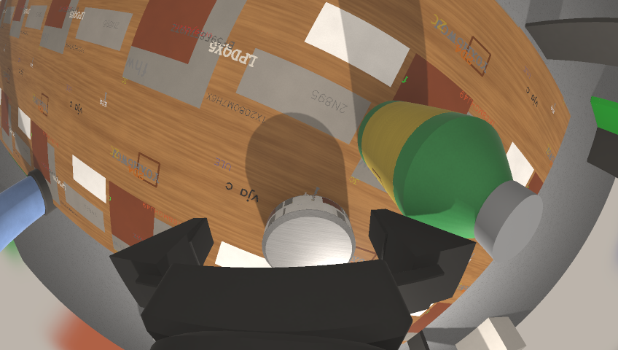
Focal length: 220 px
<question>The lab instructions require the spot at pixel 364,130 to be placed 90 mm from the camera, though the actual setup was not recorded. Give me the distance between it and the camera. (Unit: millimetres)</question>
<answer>169 mm</answer>
